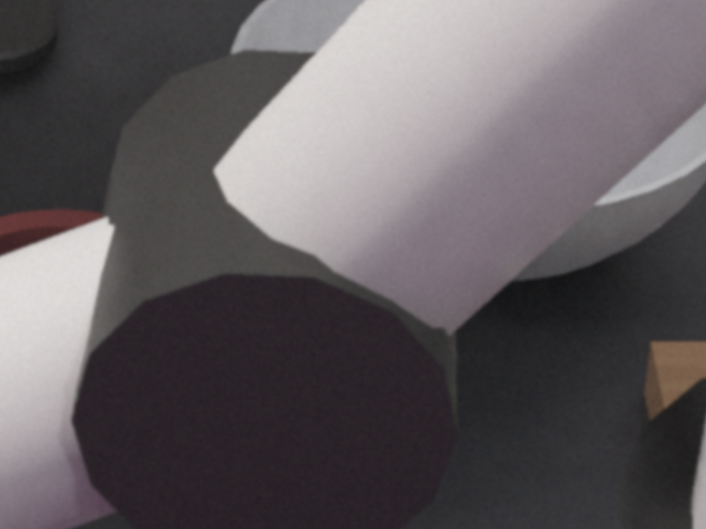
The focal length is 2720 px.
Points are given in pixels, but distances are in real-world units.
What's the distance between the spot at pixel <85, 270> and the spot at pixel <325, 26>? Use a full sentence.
The distance from the spot at pixel <85, 270> to the spot at pixel <325, 26> is 18.3 inches.
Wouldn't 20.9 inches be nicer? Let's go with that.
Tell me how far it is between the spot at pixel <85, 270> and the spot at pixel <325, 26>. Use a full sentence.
Going straight from the spot at pixel <85, 270> to the spot at pixel <325, 26> covers 18.3 inches.
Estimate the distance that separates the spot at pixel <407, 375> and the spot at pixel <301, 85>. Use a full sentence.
Measured point to point, the spot at pixel <407, 375> and the spot at pixel <301, 85> are 2.3 inches apart.
